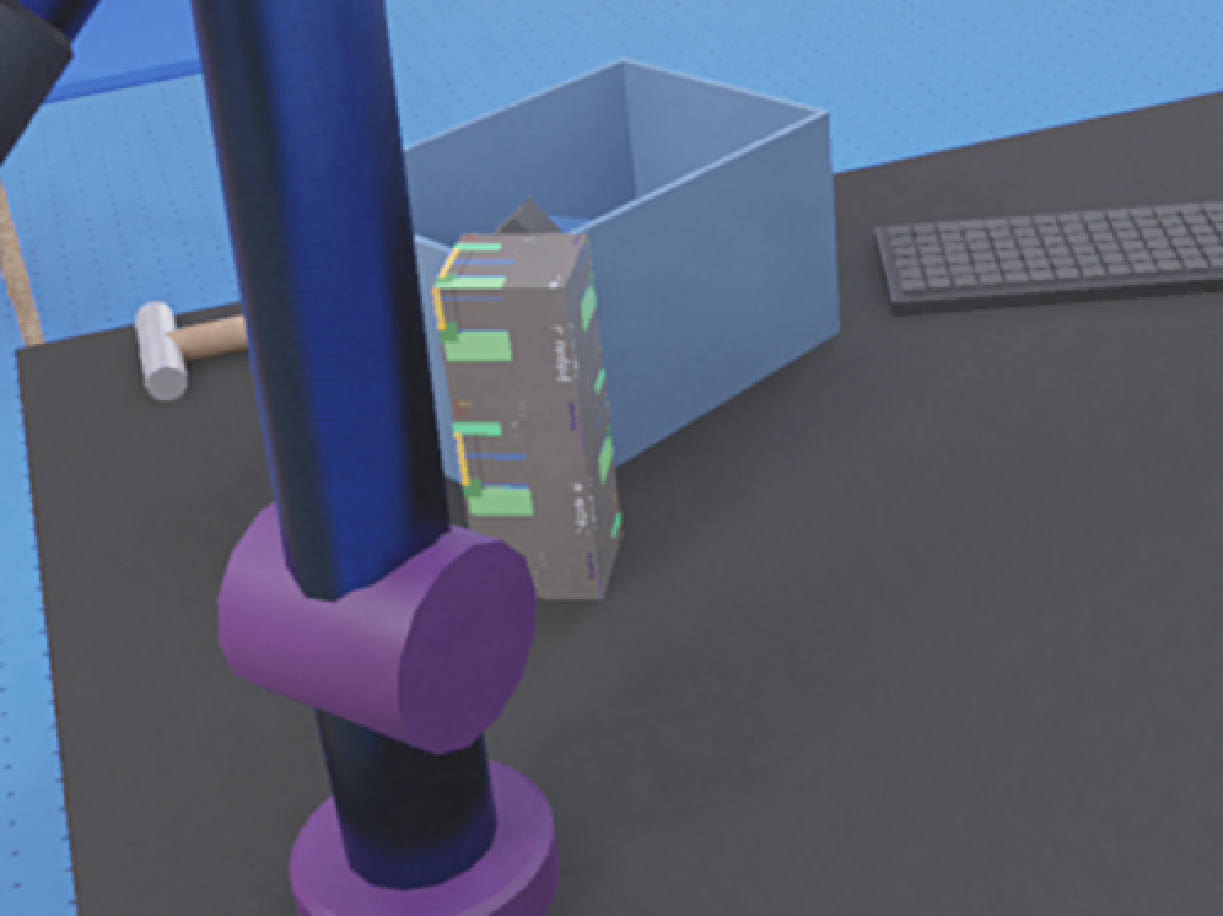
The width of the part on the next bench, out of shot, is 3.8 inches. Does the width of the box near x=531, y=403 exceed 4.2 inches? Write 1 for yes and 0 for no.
0
